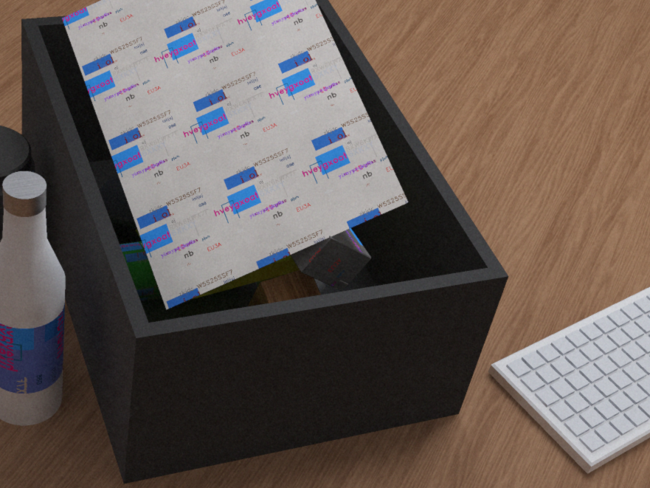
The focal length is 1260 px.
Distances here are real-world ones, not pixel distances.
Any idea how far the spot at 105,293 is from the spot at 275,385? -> ~149 millimetres.
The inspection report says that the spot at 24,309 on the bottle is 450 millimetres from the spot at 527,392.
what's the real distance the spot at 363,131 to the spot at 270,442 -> ~265 millimetres.
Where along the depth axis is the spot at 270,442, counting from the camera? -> ~1026 millimetres.
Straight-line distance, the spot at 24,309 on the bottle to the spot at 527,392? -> 450 millimetres.
